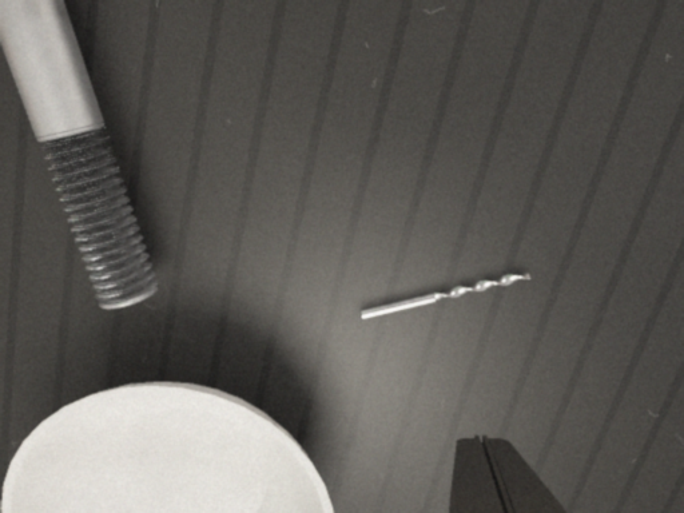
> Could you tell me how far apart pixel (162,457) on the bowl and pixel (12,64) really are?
14.6 centimeters
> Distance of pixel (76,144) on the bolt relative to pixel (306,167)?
6.9 centimeters
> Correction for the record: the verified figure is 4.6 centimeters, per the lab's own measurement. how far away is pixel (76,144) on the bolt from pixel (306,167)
4.6 centimeters
